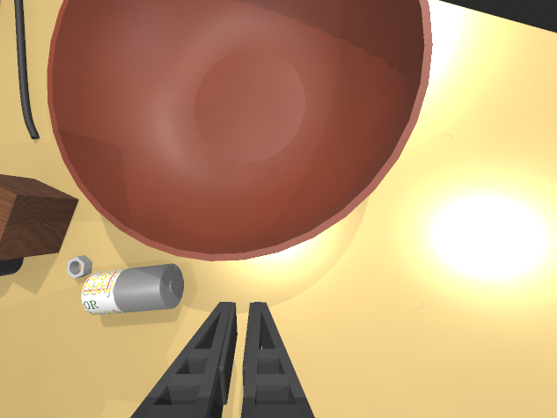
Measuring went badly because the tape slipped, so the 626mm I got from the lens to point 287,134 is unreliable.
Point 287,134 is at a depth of 163mm.
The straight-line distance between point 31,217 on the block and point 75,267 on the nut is 42mm.
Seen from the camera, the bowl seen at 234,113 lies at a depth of 169mm.
